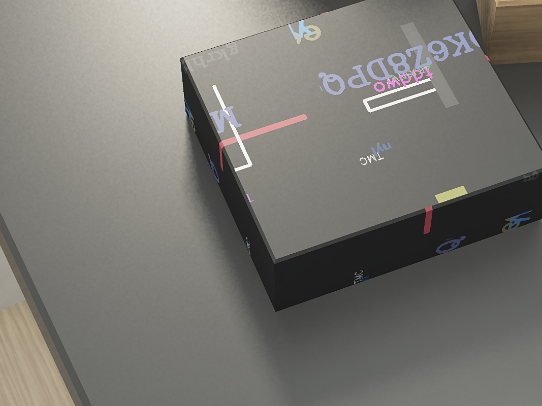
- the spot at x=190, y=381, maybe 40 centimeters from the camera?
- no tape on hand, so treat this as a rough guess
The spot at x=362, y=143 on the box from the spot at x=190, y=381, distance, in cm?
8.3

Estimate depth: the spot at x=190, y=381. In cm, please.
44.8

